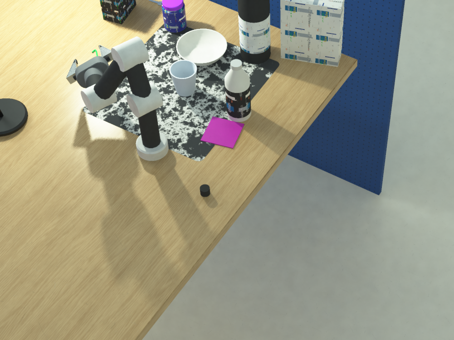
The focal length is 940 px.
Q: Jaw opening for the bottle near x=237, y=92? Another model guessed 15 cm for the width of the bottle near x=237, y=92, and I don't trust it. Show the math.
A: Distance from the camera ≈ 248.6 cm
Edges: (225, 91), (250, 90)
Apparent size = √((250 - 225)² + (91 - 90)²) = 25 px
Physical size = distance from the camera · apparent size / focal length = 248.6 · 25 / 940 = 6.6 cm
